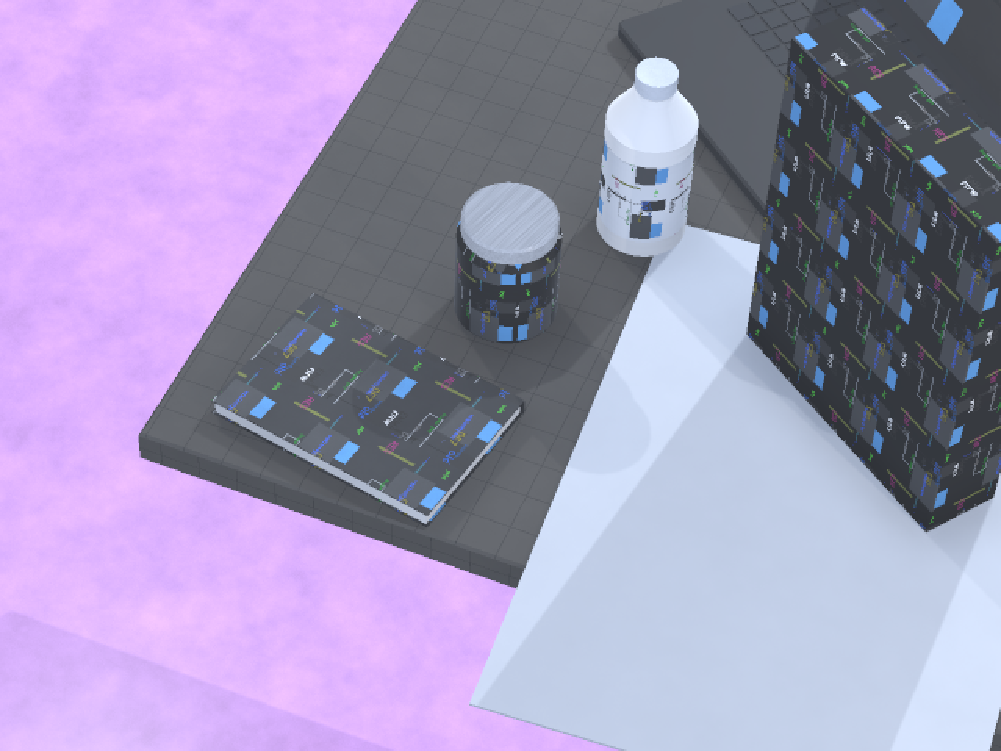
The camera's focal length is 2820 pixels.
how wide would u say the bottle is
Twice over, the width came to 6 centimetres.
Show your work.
Real span = 6.0 cm, as given
So the width is 6.0 cm.
